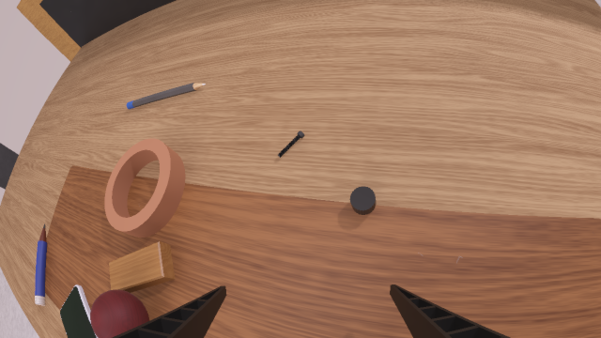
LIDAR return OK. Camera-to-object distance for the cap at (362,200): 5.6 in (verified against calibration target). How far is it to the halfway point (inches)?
That would be 2.8 in.
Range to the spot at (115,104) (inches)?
11.3 in.
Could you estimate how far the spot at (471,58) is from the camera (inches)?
The camera is 6.7 in from the spot at (471,58).
